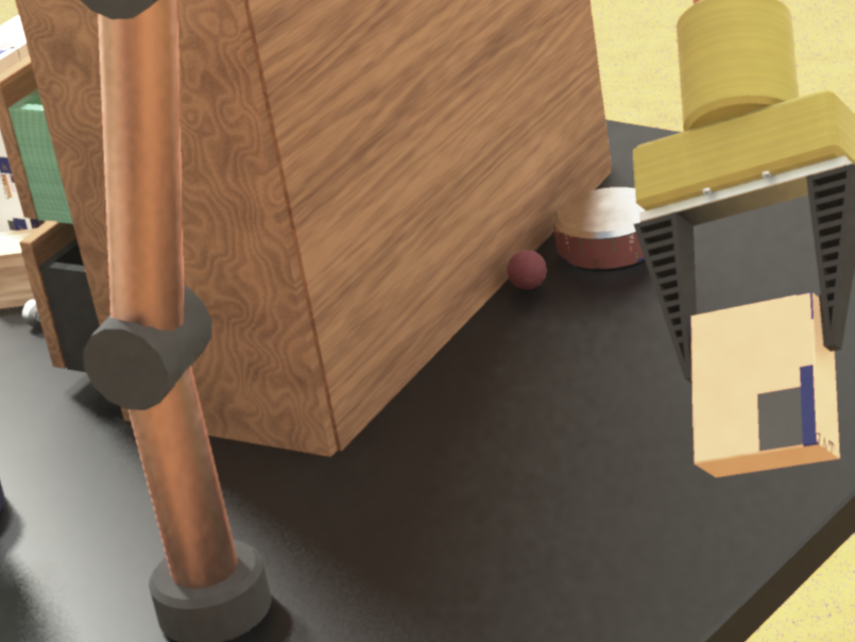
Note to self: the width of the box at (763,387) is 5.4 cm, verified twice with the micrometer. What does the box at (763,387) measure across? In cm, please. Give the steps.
Actual size ≈ 5.4 cm (your figure)
So the width is 5.4 cm.
